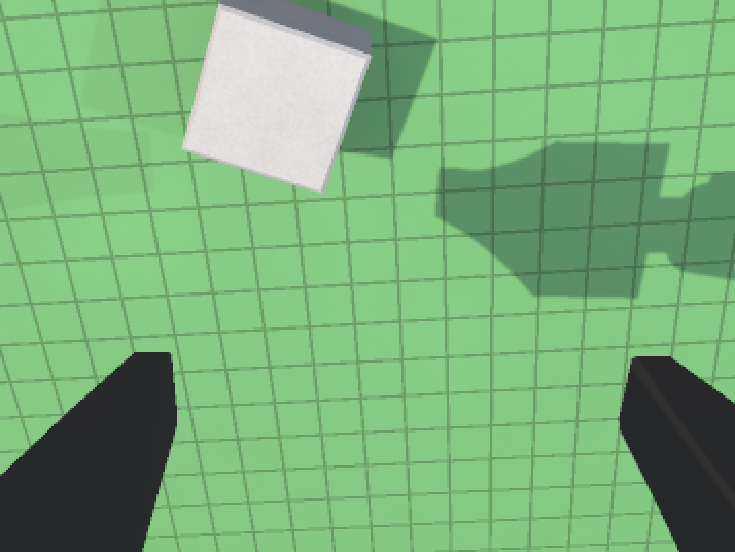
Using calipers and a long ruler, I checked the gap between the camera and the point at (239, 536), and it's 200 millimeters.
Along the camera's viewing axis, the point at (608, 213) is 158 millimeters out.
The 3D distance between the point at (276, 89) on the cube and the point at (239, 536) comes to 130 millimeters.
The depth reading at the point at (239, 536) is 200 millimeters.
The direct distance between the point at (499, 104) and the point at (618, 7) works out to 28 millimeters.
